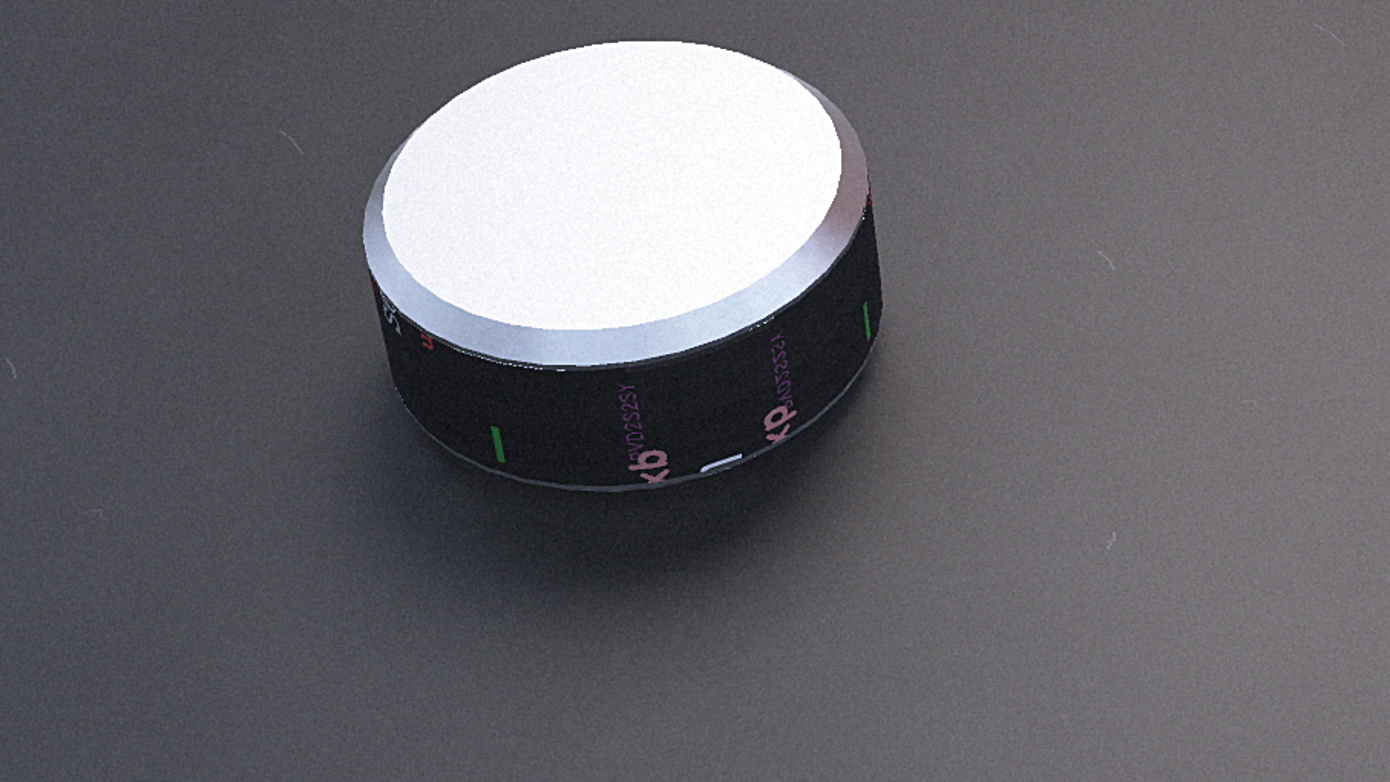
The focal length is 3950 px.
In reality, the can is 3.3 inches wide.
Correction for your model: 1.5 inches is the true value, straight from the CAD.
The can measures 1.5 inches across.
